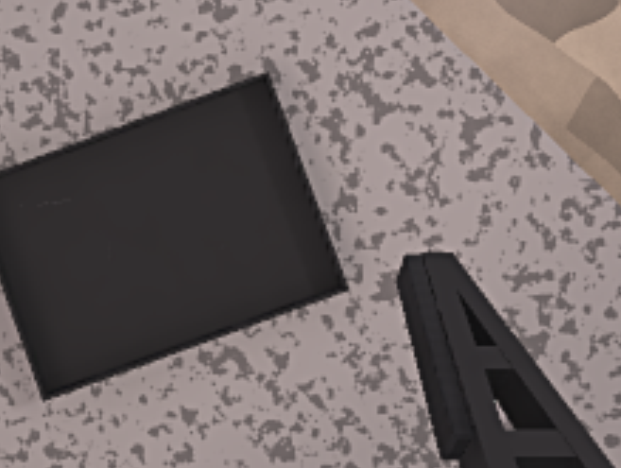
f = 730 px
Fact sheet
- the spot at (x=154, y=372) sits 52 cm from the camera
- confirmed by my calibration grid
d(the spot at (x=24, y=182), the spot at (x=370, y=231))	25.2 cm
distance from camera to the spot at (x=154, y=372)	52 cm
